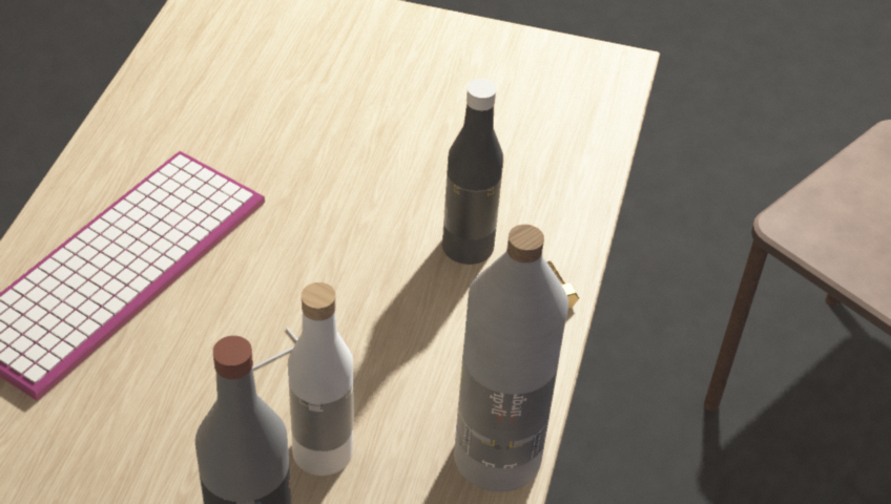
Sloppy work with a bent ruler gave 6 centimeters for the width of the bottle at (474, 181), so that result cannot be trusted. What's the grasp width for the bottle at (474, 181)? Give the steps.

Depth ≈ 144.8 cm
Opposite edges: (446, 169), (501, 173)
Apparent span = sqrt((501 - 446)^2 + (173 - 169)^2) = 55 px
Focal length ≈ 1370 px
Real span = depth * apparent span / focal length = 144.8 * 55 / 1370 = 5.8 cm
